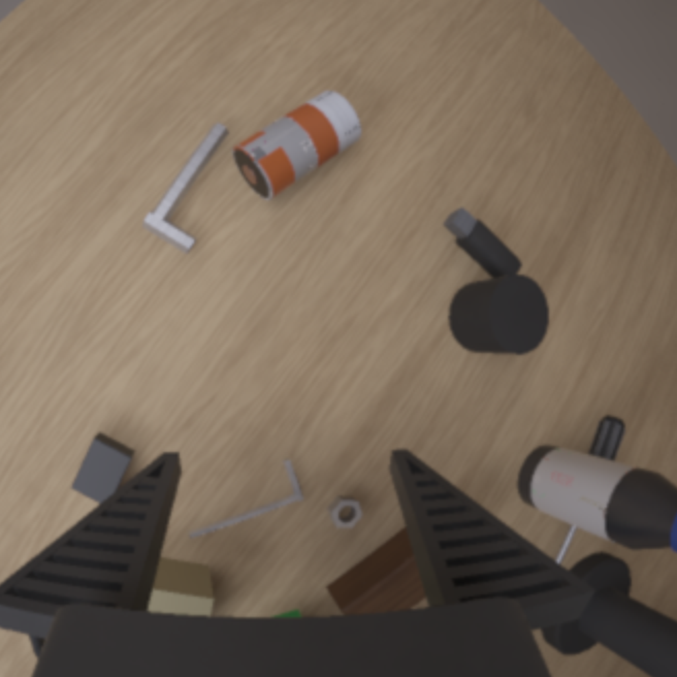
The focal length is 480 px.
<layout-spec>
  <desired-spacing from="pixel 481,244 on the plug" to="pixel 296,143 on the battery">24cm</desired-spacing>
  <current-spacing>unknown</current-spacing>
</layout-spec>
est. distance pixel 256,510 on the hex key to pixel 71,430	10.6cm
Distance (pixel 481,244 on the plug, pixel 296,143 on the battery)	12.1cm
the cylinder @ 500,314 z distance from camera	24.4cm
